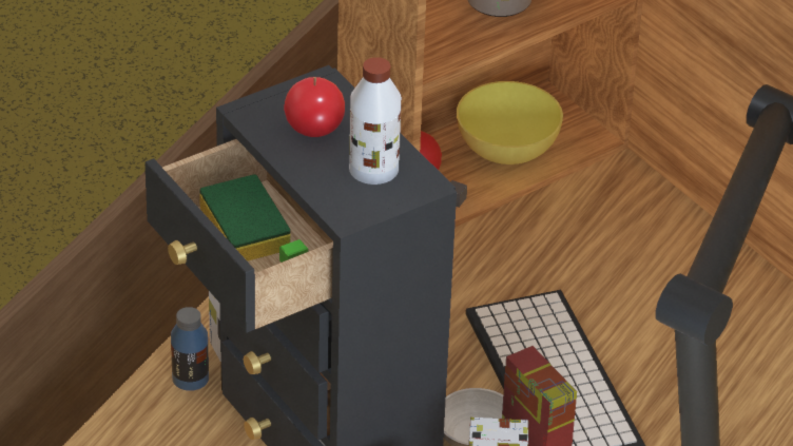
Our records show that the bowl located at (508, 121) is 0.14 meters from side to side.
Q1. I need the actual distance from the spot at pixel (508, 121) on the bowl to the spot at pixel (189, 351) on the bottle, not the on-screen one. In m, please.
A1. It comes to 0.67 meters.

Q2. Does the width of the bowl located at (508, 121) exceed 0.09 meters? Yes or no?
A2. Yes

